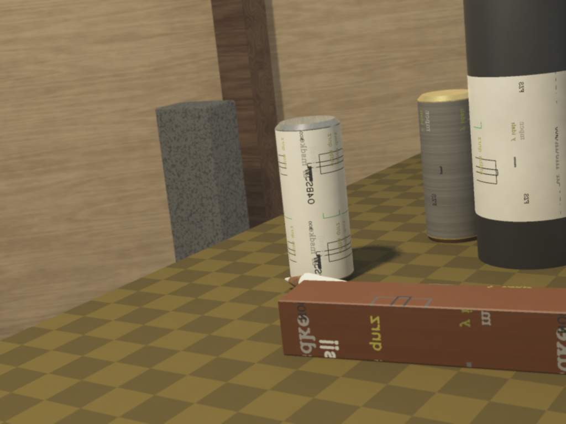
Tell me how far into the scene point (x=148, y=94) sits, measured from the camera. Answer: about 318.4 centimeters
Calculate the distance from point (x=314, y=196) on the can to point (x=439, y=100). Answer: about 16 centimeters
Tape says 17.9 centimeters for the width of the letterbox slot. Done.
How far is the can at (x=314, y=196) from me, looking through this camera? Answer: about 72.3 centimeters
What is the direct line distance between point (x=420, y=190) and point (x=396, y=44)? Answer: about 227.9 centimeters
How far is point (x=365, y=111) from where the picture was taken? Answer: about 328.7 centimeters
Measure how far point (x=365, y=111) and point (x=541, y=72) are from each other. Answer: about 260.9 centimeters
